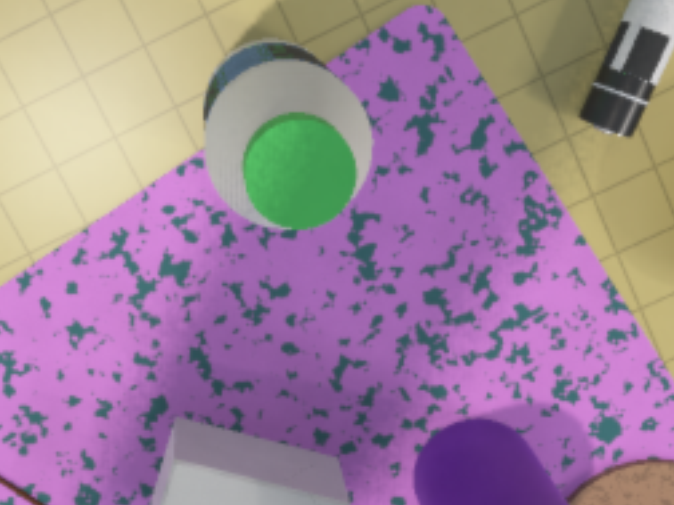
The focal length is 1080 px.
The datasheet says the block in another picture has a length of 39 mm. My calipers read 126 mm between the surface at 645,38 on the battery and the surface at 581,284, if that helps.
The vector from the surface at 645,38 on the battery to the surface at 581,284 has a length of 126 mm.
